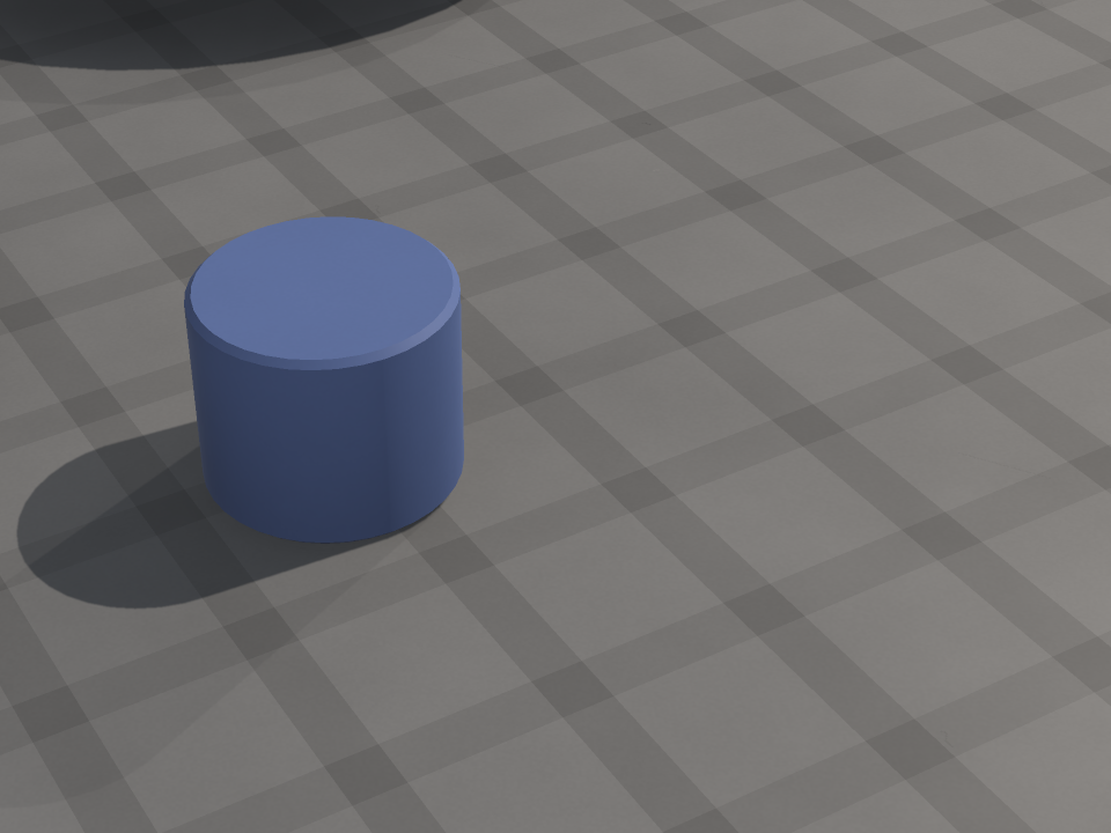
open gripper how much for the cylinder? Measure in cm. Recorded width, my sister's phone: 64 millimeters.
around 4.7 centimetres
